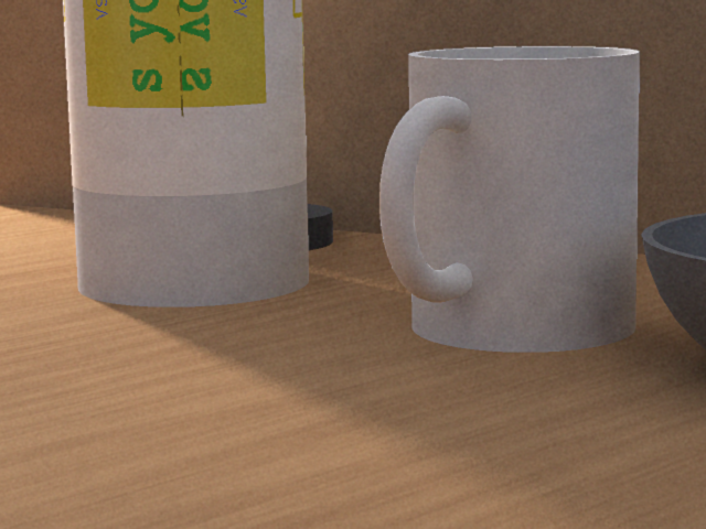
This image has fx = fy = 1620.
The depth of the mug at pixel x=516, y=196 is 49.3 cm.
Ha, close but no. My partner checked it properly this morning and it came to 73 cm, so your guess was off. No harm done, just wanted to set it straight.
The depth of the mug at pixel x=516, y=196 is 73 cm.
